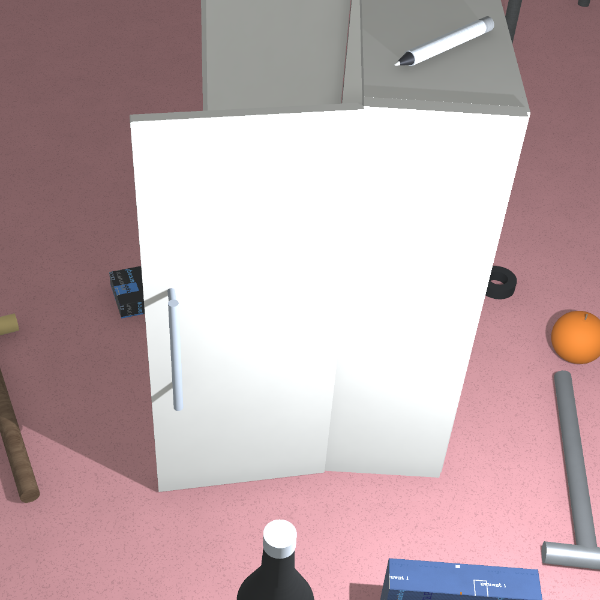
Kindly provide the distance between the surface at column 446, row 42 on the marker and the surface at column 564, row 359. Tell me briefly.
Approximately 627 mm.
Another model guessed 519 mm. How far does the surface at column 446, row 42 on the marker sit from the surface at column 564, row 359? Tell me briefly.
Somewhere around 627 mm.
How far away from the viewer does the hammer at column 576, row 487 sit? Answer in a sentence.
It's about 1264 mm away.
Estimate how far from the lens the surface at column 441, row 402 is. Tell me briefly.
Roughly 1191 mm from the viewpoint.
